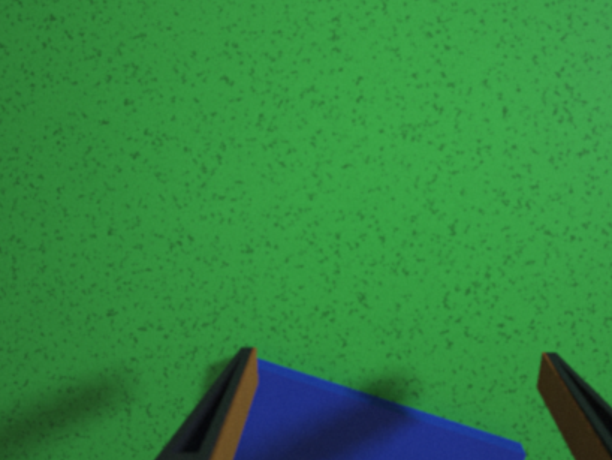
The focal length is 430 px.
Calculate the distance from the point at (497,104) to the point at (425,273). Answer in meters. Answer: ~0.051 meters
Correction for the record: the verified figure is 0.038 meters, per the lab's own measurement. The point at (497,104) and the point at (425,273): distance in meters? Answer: 0.038 meters
